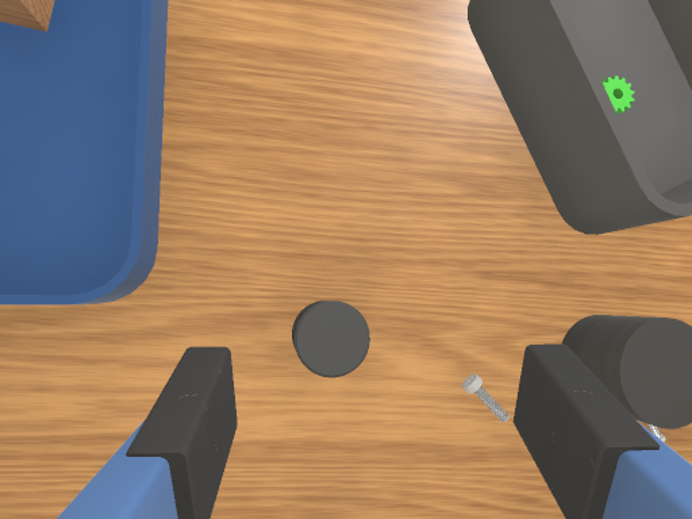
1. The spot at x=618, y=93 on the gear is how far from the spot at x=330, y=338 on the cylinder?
Roughly 0.239 meters.
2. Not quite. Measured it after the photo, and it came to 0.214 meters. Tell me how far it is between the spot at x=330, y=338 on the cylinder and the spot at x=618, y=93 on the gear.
0.214 meters
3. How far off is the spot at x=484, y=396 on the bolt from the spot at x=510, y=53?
Straight line: 0.179 meters.
